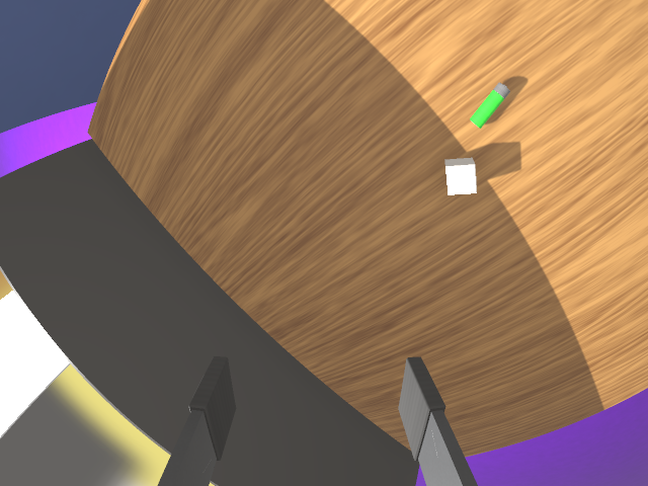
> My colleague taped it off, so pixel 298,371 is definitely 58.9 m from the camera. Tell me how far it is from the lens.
I think there's been a mix-up: it looks like 58.9 cm, not 58.9 m.
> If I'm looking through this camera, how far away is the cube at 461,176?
29 cm
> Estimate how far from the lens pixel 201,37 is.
32.5 cm
